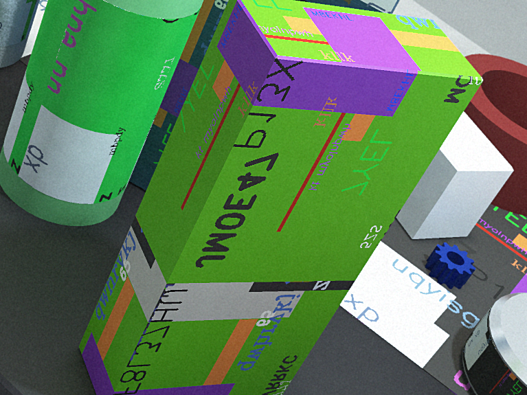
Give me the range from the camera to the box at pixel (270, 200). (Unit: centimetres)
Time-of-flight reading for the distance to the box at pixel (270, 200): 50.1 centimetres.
50.1
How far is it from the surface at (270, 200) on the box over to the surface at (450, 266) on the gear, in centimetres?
31.8
